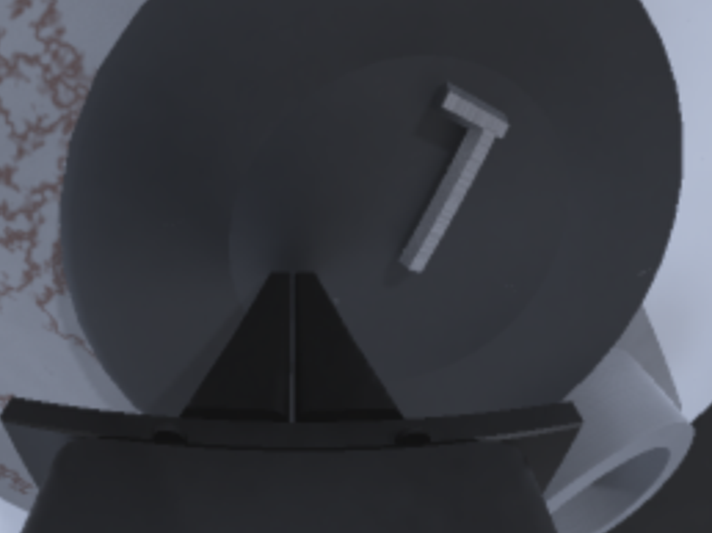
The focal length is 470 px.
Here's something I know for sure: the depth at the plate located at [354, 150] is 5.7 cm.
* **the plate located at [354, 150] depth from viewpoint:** 5.7 cm
